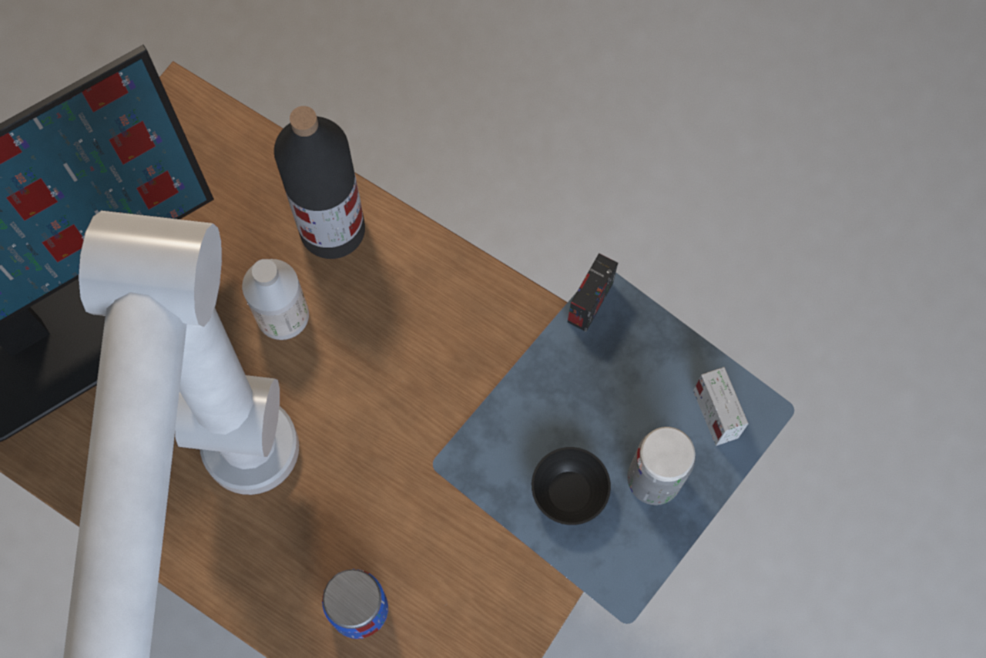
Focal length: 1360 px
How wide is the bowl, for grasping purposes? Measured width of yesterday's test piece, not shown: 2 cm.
Approx. 10 cm.
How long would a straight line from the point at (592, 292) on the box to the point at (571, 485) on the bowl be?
Approx. 24 cm.
